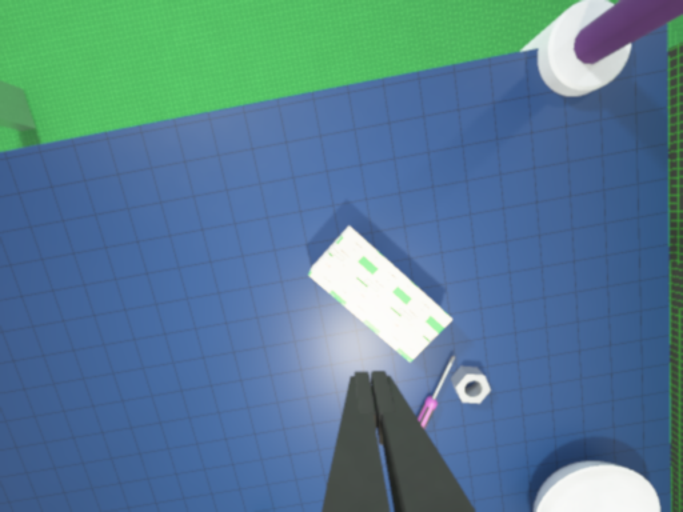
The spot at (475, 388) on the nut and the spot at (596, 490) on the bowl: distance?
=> approximately 249 millimetres
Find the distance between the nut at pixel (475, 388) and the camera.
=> approximately 390 millimetres
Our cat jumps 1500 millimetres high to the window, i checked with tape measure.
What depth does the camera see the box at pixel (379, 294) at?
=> approximately 334 millimetres
